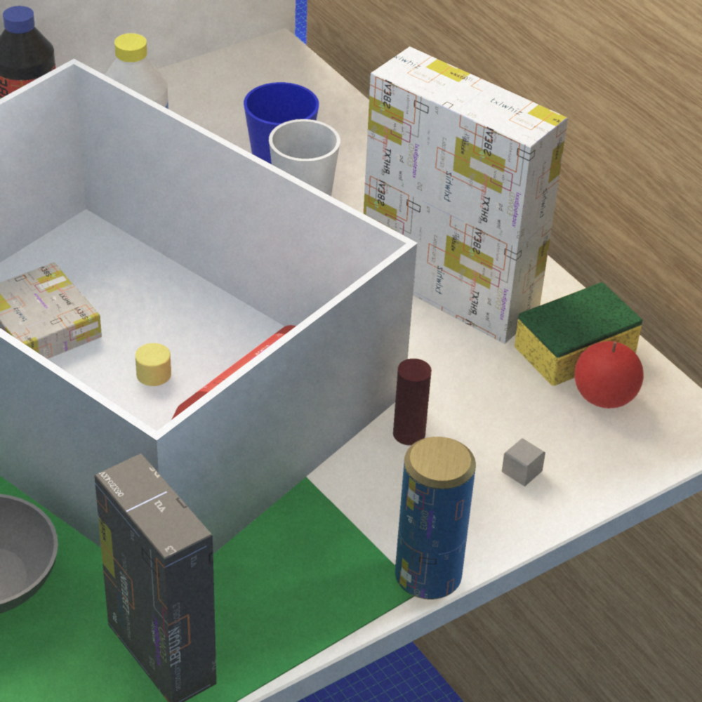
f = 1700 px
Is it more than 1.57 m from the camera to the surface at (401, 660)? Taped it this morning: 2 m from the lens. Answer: yes
